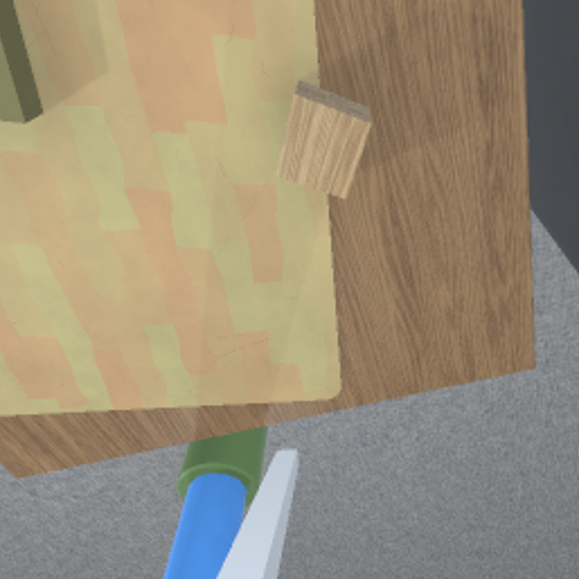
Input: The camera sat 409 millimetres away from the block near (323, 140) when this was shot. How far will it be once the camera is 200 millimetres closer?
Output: 209 millimetres
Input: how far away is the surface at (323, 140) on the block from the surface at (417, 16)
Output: 115 millimetres
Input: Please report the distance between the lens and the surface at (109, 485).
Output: 2349 millimetres
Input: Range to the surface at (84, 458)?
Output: 688 millimetres
